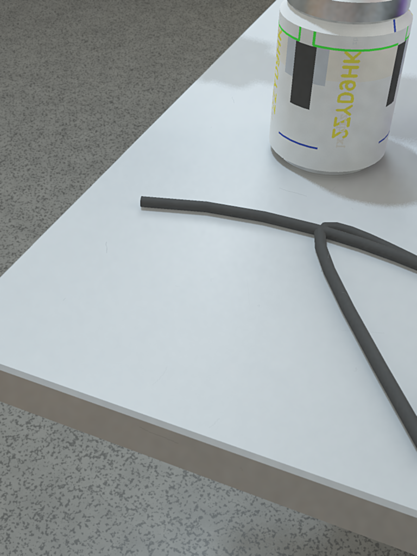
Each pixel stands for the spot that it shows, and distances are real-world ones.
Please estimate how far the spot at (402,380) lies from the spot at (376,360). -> ~0.016m.
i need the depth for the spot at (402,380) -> ~0.328m.
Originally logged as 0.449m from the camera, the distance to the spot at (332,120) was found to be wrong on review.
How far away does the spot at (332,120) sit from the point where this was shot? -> ~0.432m.
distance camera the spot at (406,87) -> ~0.568m.
